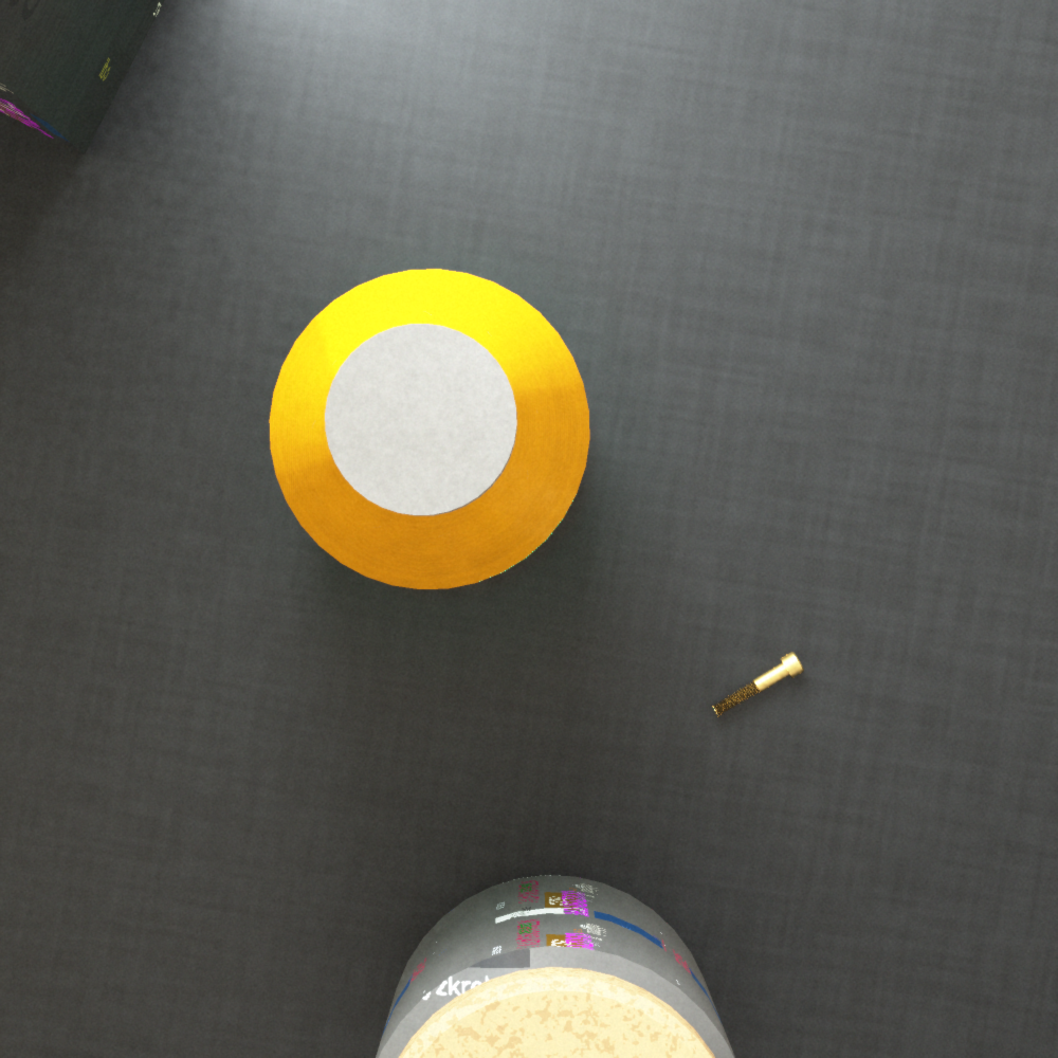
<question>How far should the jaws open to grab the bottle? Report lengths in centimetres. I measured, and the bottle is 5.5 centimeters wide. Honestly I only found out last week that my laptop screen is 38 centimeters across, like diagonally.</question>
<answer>5.5 centimeters</answer>
